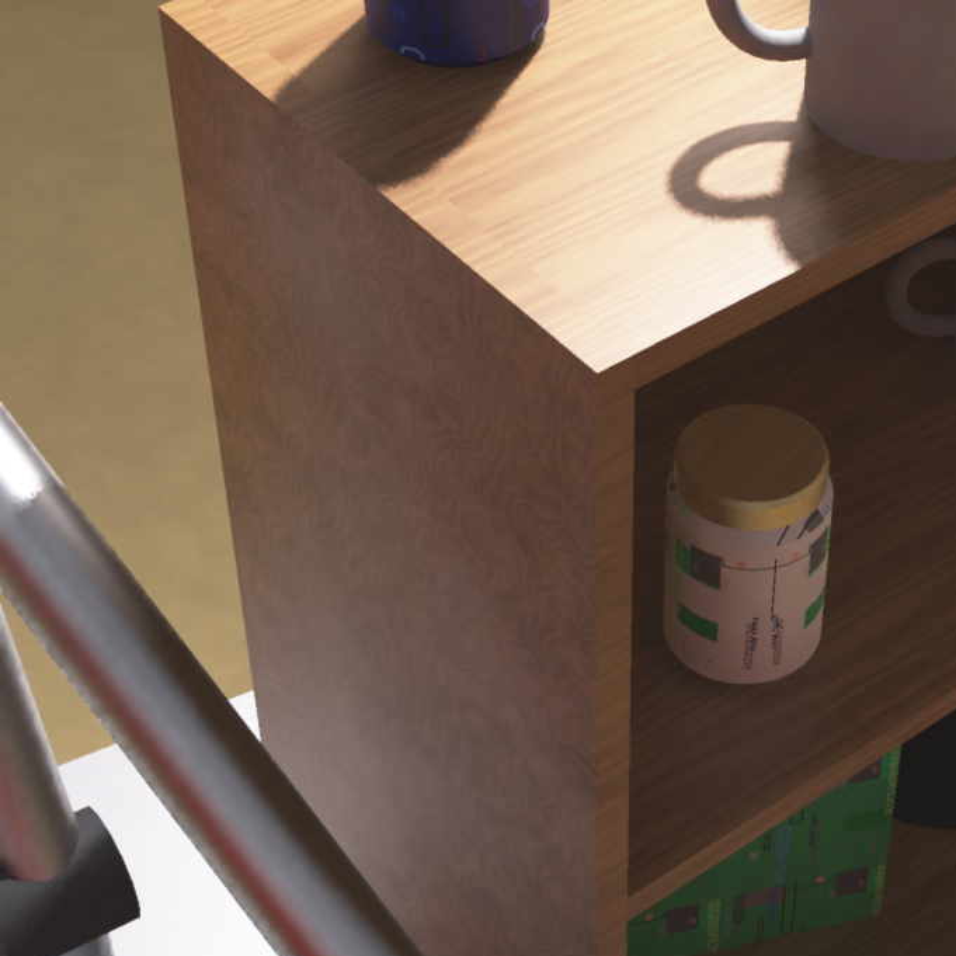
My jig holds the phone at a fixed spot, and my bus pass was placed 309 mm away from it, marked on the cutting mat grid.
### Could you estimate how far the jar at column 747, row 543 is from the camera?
about 972 mm

